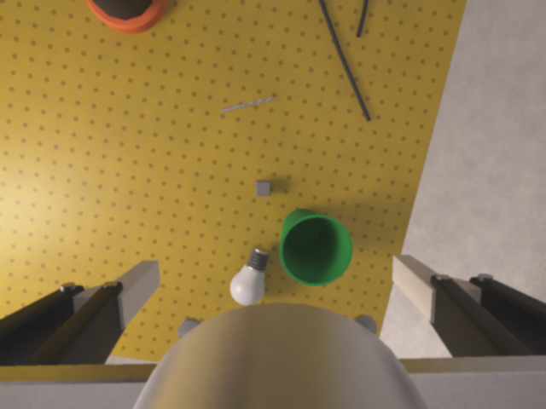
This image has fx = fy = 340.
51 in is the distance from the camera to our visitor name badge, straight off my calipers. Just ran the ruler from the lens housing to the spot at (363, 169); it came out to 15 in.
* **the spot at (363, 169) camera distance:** 15 in
